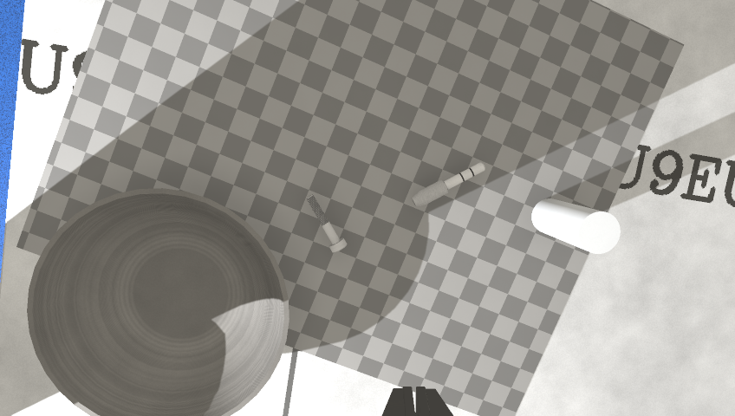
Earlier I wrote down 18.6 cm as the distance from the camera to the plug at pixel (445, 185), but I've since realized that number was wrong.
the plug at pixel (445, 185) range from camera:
35.7 cm.
